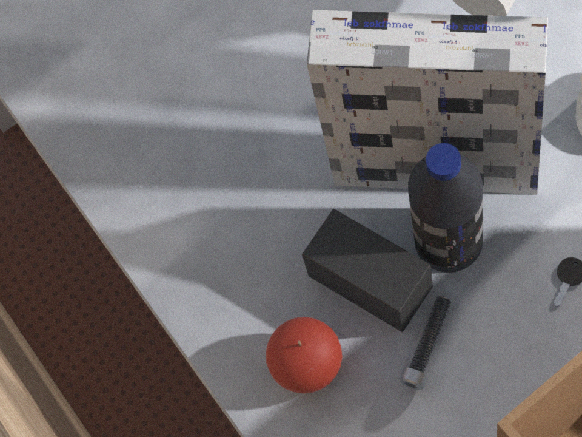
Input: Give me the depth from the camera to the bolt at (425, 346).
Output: 158 centimeters
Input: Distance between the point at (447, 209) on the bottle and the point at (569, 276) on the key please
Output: 19 centimeters
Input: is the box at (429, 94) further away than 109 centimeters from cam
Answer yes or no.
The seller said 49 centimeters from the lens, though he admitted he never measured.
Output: yes
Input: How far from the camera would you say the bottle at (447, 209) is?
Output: 148 centimeters
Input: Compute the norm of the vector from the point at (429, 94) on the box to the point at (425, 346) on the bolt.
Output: 26 centimeters
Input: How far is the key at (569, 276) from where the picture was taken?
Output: 161 centimeters
